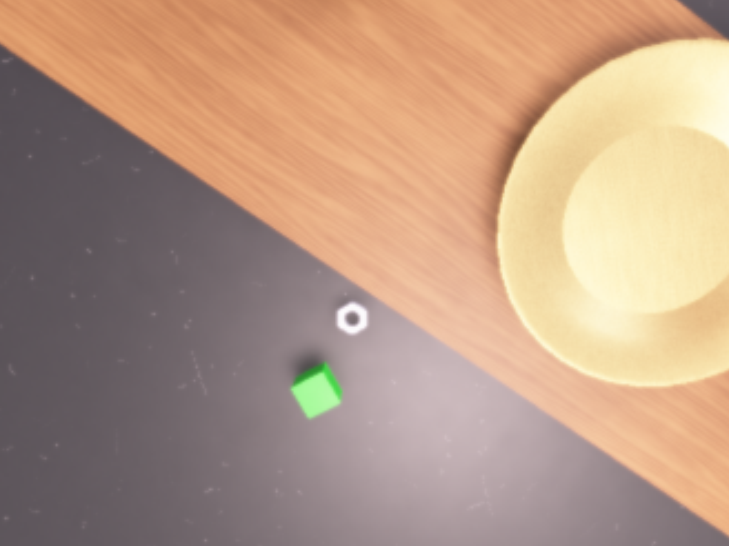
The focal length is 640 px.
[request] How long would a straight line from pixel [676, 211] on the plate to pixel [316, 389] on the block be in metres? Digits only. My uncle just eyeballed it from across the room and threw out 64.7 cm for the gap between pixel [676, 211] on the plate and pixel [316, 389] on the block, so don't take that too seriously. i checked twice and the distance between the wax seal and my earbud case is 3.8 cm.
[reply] 0.228
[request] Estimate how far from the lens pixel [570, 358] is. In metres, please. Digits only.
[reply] 0.376
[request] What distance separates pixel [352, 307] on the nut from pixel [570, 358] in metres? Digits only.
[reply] 0.13
